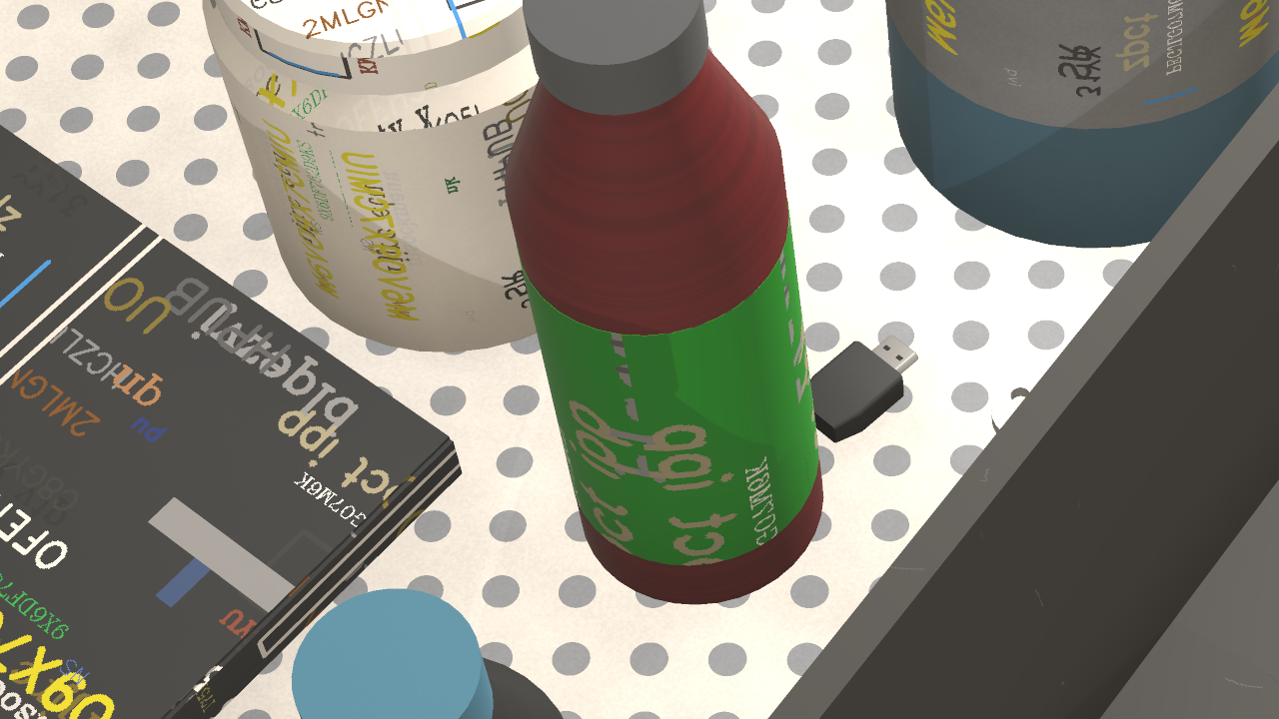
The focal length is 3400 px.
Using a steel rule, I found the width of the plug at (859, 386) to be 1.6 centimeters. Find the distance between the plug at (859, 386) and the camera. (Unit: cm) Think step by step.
True size = 1.6 cm (your figure)
Edge pixels: (836, 355), (884, 412)
Size in the image = sqrt((884 - 836)^2 + (412 - 355)^2) = 75 px
Depth = focal length * true size / size in the image = 3400 * 1.6 / 75 = 72.5 cm
